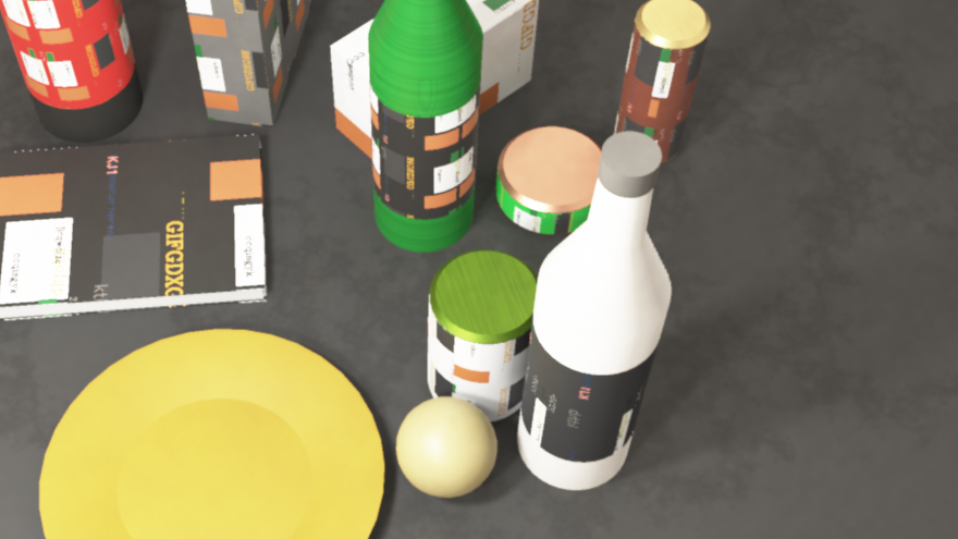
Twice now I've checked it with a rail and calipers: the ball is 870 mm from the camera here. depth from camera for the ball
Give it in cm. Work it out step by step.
Distance = 87.0 cm (your figure)
Answer: 87.0 cm
